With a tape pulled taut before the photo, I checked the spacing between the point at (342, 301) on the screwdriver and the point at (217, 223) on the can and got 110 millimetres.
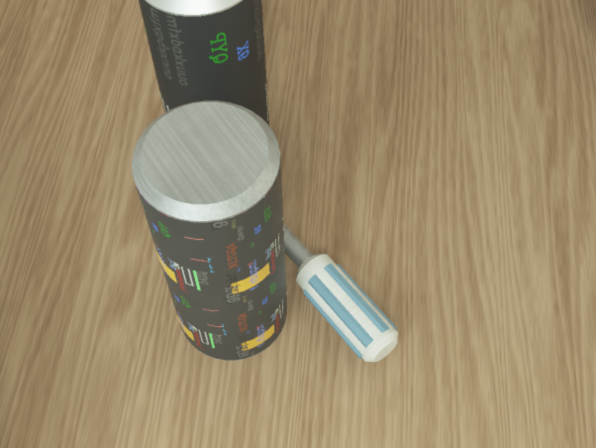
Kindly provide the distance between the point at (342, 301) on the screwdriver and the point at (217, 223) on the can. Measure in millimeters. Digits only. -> 110
